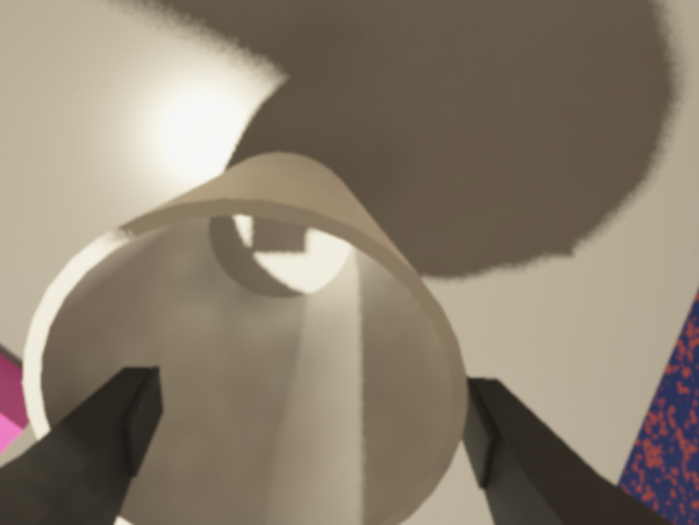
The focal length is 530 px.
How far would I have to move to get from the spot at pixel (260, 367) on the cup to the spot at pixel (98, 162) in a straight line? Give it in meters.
Roughly 0.096m.
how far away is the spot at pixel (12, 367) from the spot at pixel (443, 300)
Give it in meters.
Roughly 0.181m.
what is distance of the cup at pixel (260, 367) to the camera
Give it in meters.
Roughly 0.171m.
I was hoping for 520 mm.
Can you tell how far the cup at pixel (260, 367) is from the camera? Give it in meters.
Roughly 0.171m.
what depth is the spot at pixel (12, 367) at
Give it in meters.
Roughly 0.215m.
